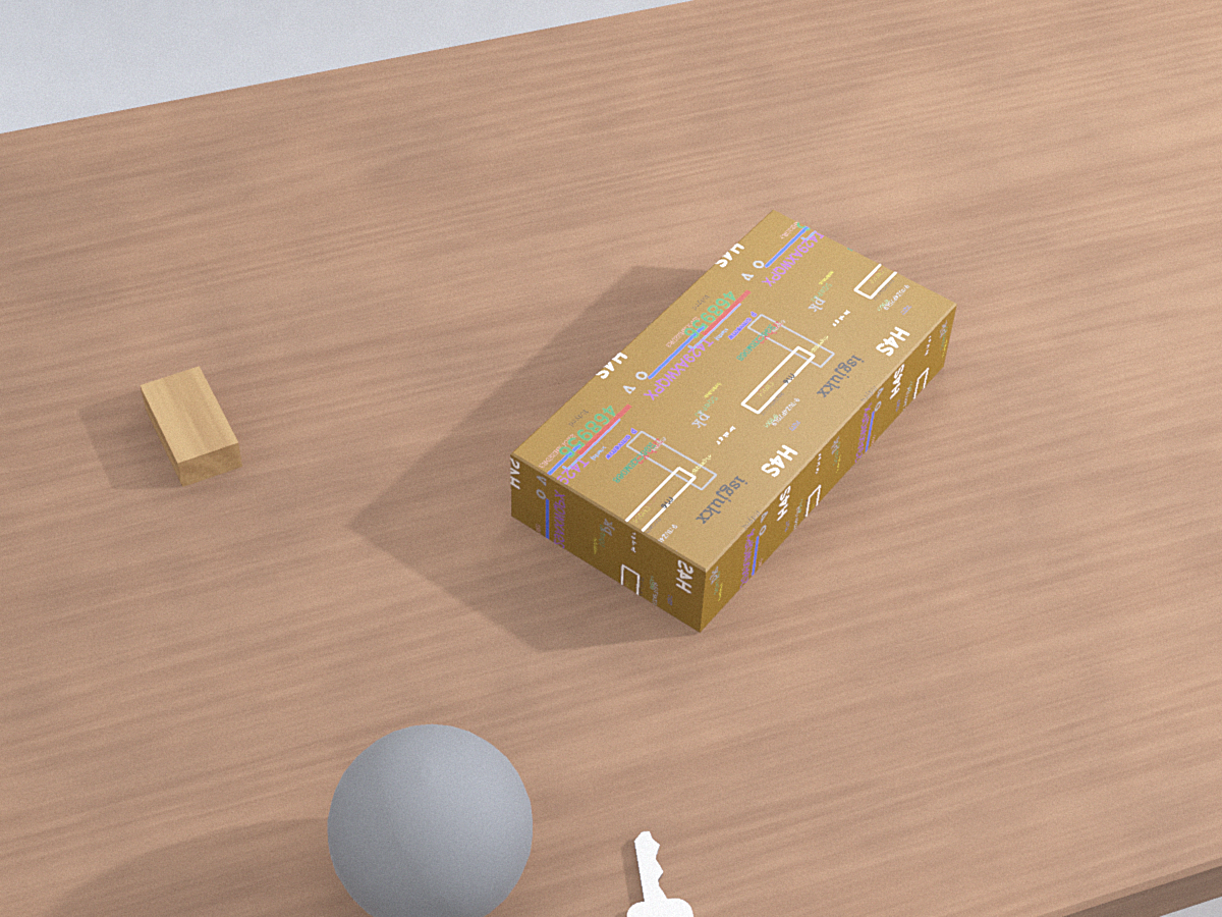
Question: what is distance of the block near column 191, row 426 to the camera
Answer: 799 mm

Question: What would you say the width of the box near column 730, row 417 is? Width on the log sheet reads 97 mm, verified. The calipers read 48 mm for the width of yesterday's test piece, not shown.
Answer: 97 mm

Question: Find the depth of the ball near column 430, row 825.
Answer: 631 mm

